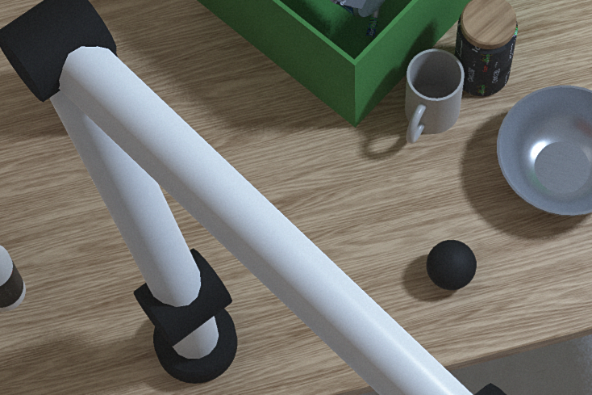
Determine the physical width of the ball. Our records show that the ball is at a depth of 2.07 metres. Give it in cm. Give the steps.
Distance from the camera ≈ 207.0 cm, as given
Opposite edges: (426, 264), (476, 264)
Size in the image = 476 − 426 = 50 px
Focal length ≈ 1770 px
Physical size = distance from the camera × size in the image / focal length = 207.0 × 50 / 1770 = 5.8 cm
